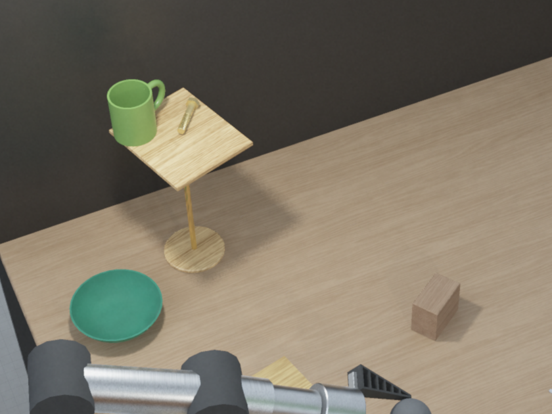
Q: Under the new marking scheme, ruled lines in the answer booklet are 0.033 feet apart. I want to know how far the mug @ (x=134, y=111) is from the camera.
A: Approximately 6.5 feet.
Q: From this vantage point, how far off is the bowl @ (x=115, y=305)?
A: Its depth is about 7.1 feet.
